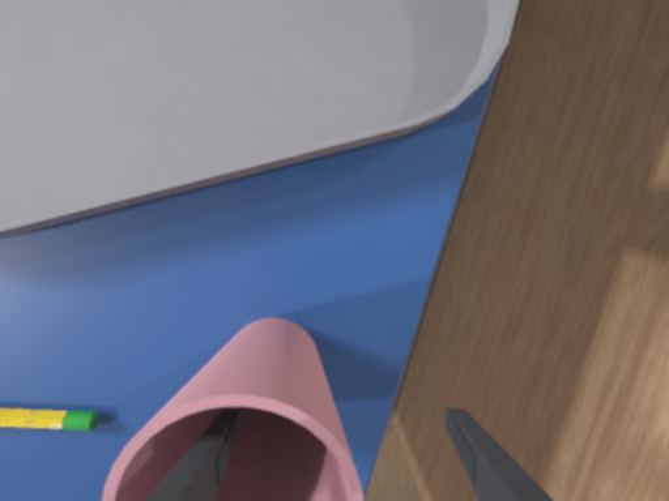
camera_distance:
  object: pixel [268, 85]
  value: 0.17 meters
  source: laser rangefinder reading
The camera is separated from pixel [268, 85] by 0.17 meters.
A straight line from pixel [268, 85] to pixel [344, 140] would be 0.04 meters long.
